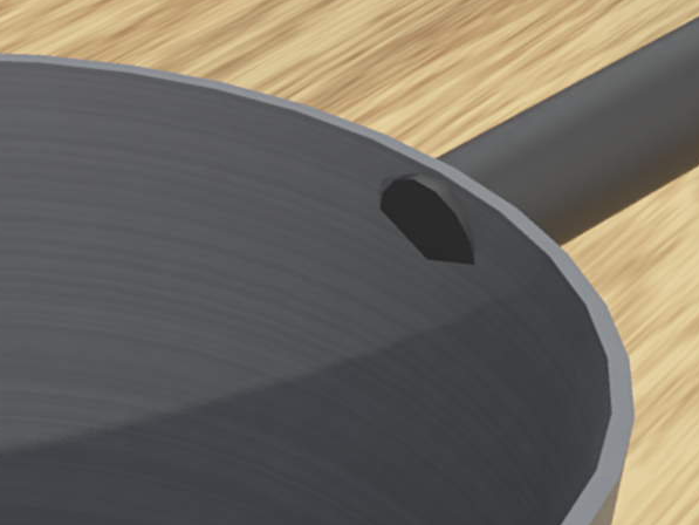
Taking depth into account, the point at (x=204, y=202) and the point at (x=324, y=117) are 3 cm apart.
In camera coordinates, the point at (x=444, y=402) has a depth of 39 cm.
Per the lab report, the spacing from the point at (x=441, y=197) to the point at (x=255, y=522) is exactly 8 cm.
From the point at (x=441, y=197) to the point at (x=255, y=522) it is 8 cm.
